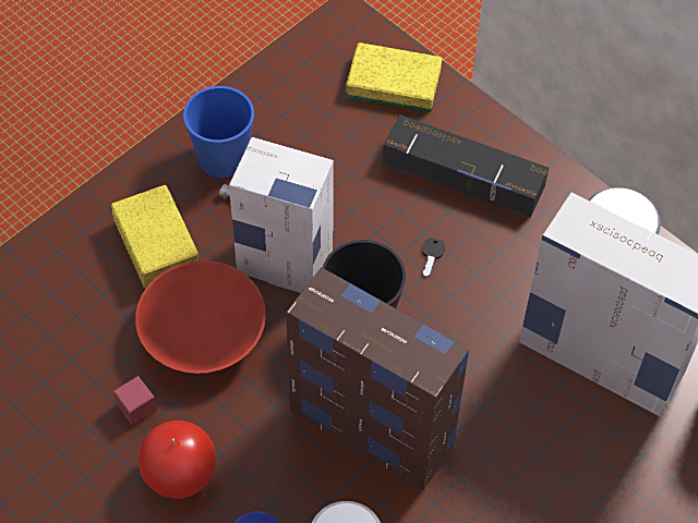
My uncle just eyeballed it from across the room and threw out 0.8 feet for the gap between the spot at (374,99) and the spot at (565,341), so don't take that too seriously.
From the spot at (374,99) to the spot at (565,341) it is 1.3 feet.
